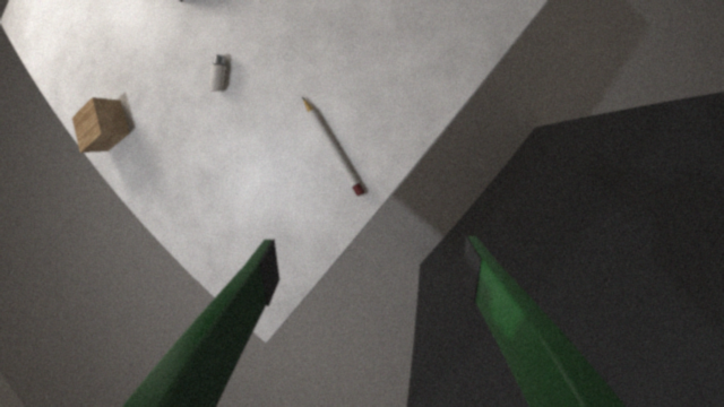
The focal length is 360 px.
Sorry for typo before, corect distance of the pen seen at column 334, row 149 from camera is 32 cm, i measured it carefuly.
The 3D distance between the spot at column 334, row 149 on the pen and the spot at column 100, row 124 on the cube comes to 26.7 cm.
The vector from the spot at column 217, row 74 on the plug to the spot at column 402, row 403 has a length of 124.2 cm.
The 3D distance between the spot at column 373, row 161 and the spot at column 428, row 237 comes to 79.3 cm.
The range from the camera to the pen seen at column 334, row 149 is 32 cm.
